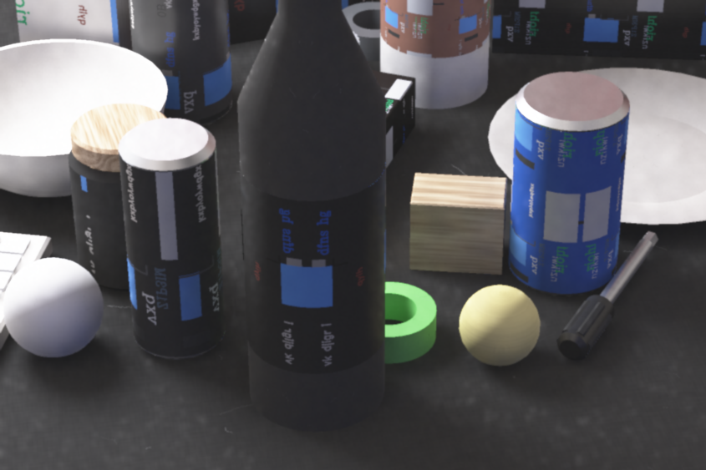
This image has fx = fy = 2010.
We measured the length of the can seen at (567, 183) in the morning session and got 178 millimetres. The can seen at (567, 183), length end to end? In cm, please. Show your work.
Physical span ≈ 17.8 cm, as given
So the length is 17.8 cm.
